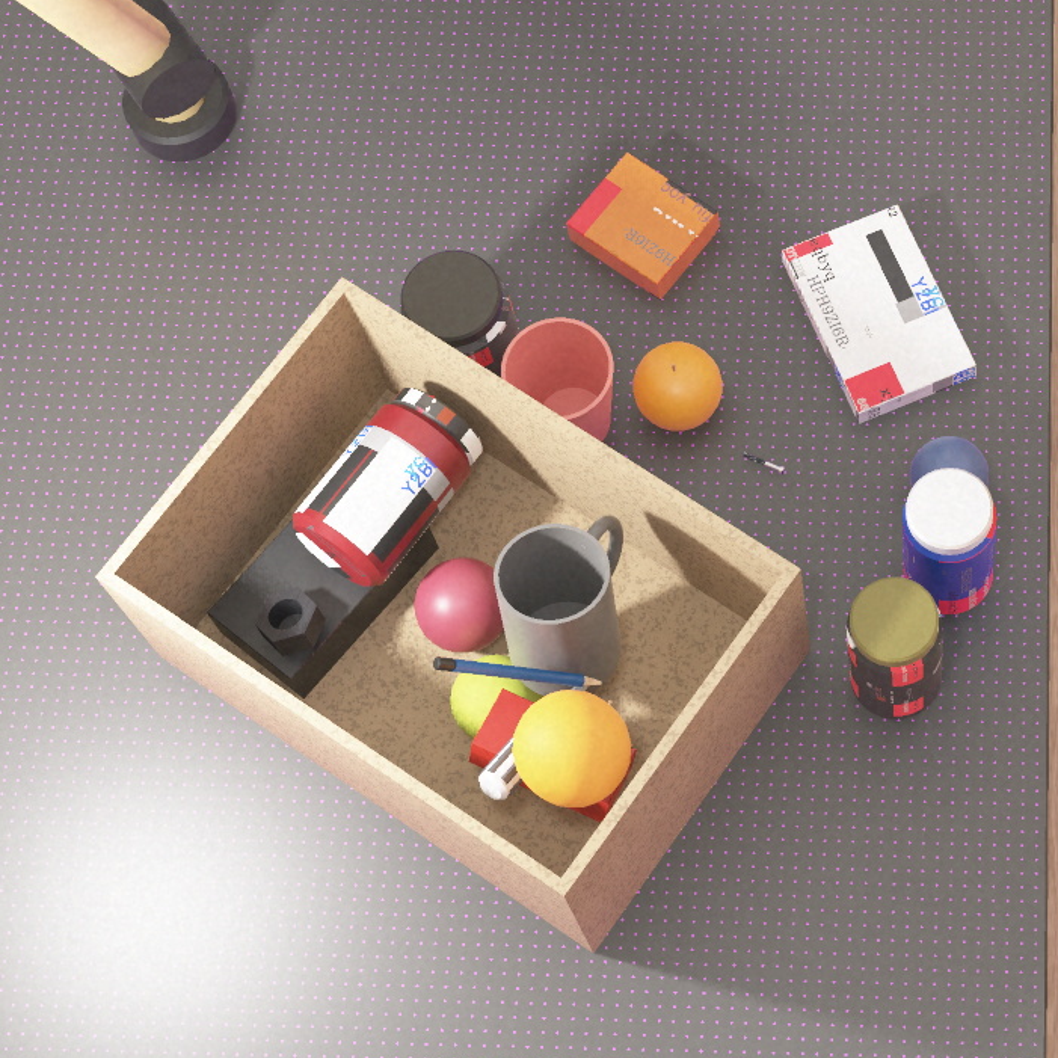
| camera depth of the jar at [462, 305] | 6.5 feet |
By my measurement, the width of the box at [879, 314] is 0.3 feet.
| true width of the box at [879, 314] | 0.3 feet |
